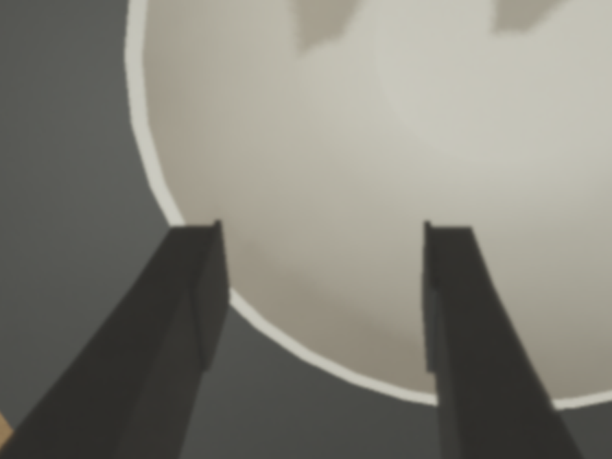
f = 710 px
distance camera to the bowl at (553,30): 6.4 inches
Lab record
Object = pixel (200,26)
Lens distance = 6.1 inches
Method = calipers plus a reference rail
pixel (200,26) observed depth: 6.1 inches
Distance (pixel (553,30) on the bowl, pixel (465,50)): 0.9 inches
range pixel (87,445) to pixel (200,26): 3.8 inches
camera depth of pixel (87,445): 3.5 inches
